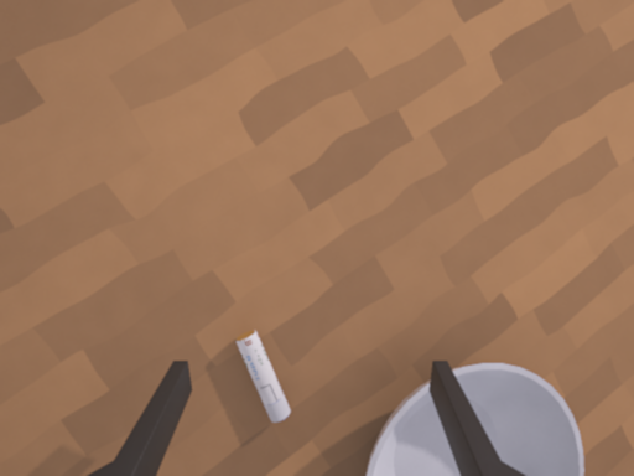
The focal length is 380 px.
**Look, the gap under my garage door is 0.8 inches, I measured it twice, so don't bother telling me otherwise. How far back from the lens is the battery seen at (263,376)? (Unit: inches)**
7.1

